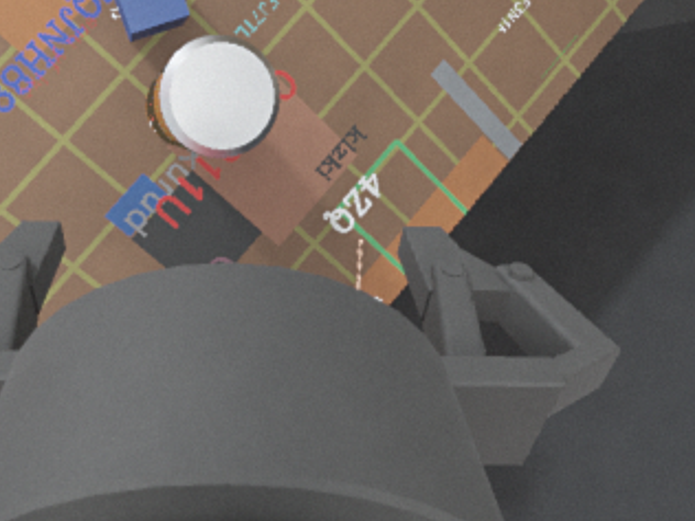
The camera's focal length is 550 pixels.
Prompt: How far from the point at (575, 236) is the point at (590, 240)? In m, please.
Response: 0.025m

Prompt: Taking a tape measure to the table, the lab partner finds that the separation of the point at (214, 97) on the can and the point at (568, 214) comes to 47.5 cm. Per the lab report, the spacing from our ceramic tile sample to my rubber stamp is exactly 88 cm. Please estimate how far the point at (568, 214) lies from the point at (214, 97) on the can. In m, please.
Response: 0.475m

